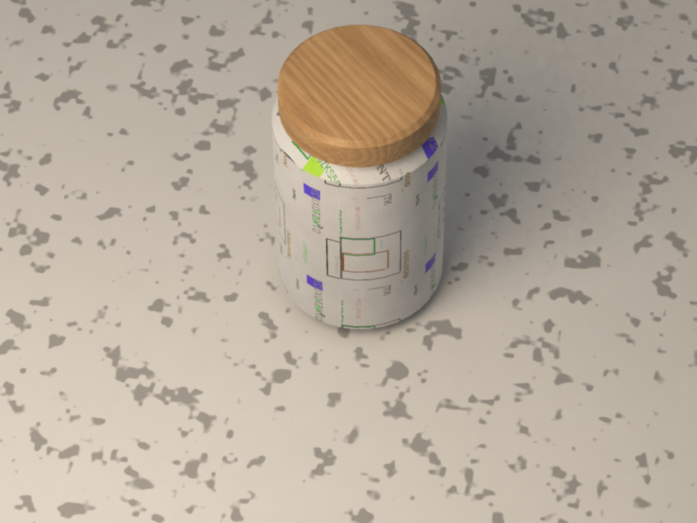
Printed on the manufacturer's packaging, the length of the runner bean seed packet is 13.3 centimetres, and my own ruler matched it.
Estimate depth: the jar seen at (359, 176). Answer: 99.6 centimetres.
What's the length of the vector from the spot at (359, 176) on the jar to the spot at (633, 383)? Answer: 14.8 centimetres.
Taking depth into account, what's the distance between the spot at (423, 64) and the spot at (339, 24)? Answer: 17.6 centimetres.
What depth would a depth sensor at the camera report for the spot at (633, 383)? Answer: 105.9 centimetres.
